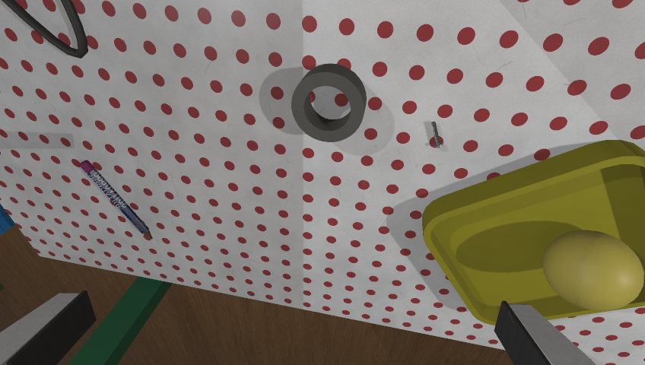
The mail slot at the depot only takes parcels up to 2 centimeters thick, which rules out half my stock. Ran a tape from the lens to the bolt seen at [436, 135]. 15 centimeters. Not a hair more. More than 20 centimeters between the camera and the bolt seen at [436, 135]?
No

